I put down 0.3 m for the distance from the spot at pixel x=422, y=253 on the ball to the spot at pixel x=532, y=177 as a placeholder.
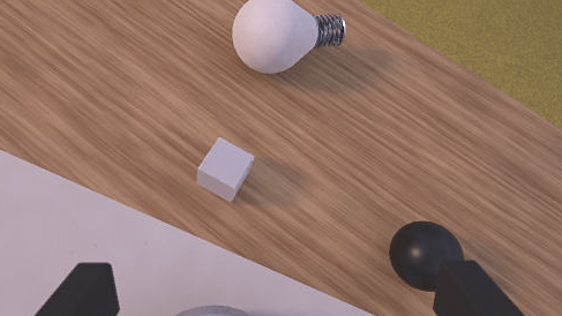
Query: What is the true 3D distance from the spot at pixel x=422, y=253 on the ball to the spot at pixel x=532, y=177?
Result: Looks like 0.169 m.
